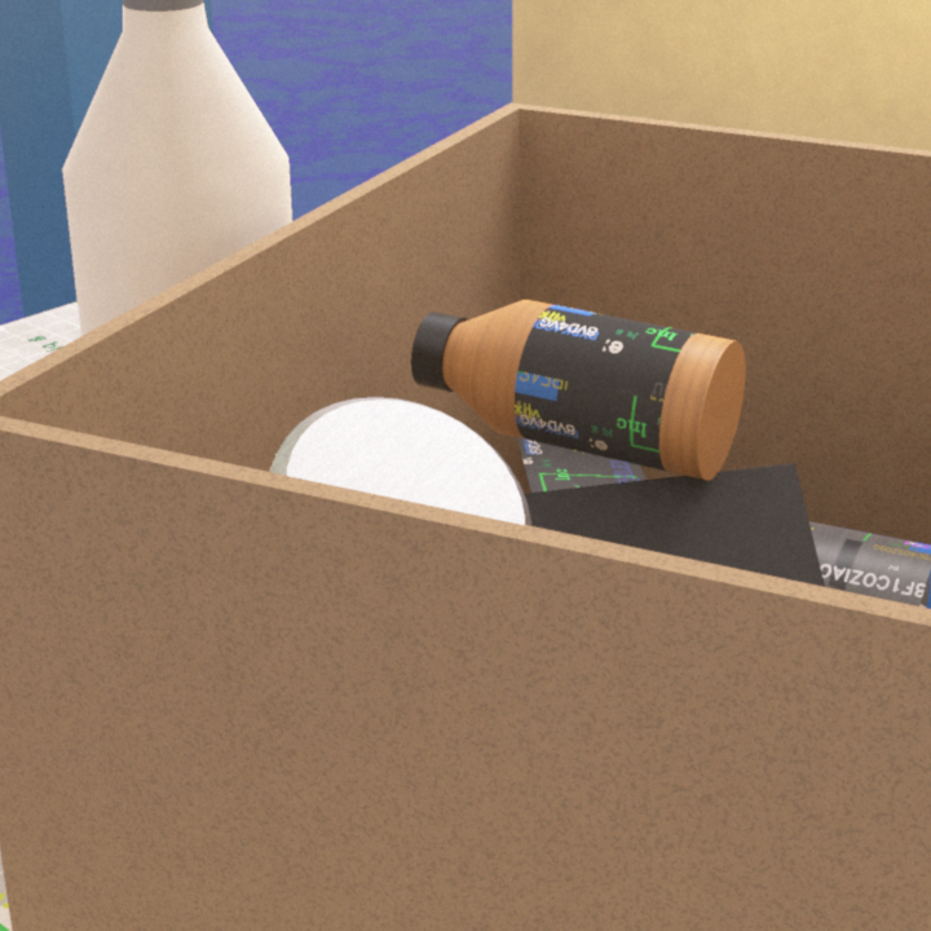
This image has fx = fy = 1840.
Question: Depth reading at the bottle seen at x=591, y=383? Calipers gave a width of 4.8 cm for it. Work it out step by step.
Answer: Physical size: about 4.8 cm (as stated)
Edges: (561, 446), (591, 314)
Size in the image = sqrt((591 - 561)^2 + (446 - 314)^2) = 135 px
Distance from the camera = focal length * physical size / size in the image = 1840 * 4.8 / 135 = 65.4 cm
